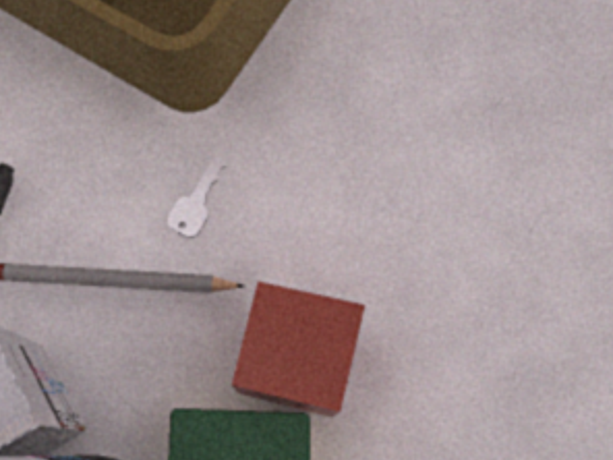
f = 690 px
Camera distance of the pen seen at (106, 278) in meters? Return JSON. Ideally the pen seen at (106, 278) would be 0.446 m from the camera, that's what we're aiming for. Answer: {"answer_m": 0.346}
